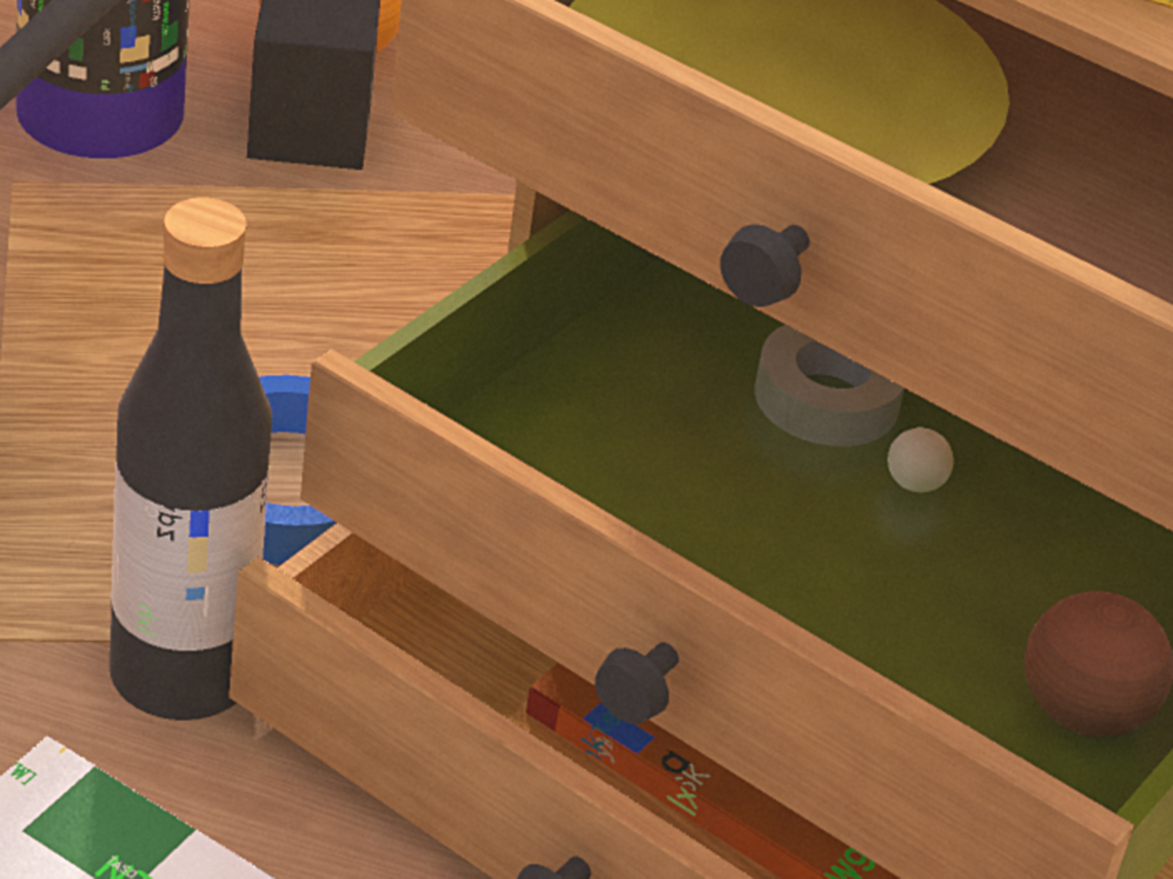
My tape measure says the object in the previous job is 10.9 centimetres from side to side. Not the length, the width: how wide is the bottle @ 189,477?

I'd estimate 5.8 centimetres.

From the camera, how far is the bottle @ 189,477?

Close to 111.9 centimetres.

